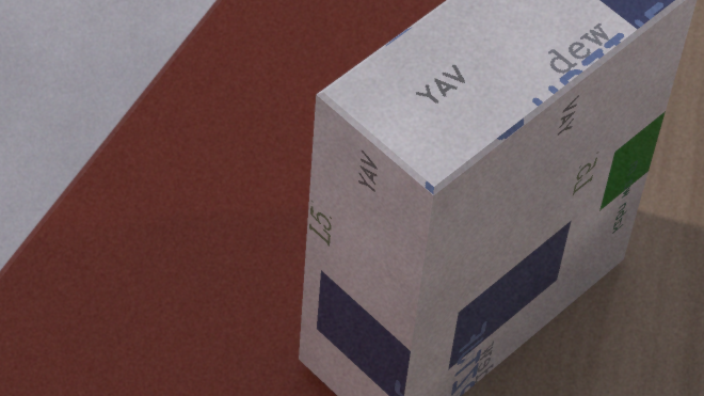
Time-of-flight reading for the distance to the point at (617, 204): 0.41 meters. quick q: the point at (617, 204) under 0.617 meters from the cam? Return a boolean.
true
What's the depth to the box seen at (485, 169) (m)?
0.349 meters
